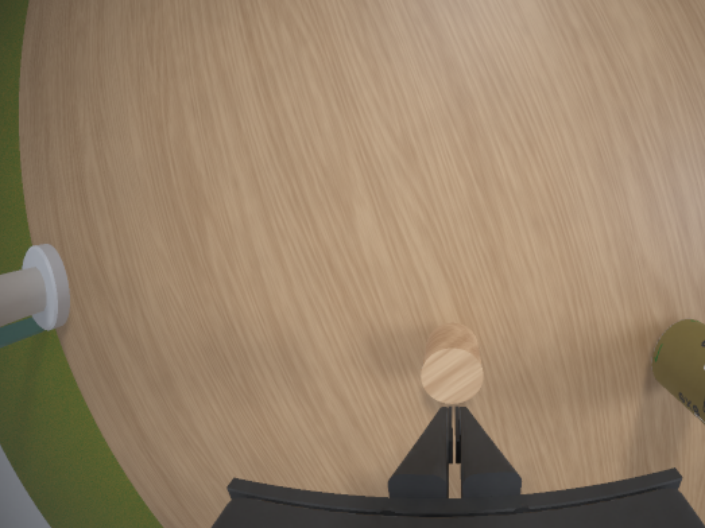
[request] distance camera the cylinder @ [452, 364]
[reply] 18.2 cm.
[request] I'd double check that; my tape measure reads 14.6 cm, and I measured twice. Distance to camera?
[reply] 14.6 cm.
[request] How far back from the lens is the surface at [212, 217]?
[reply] 20.6 cm.
